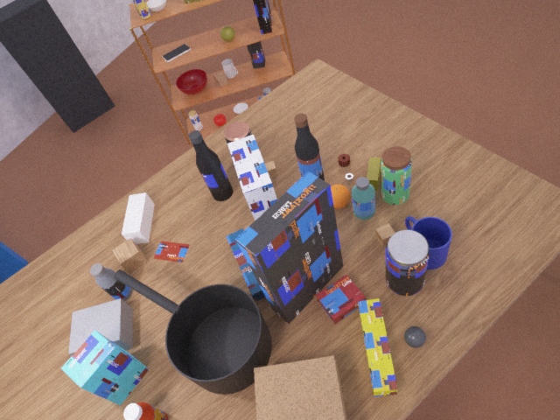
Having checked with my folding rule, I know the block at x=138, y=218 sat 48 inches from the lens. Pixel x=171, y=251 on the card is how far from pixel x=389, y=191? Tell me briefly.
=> 24 inches
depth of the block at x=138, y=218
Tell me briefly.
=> That's given as 48 inches.
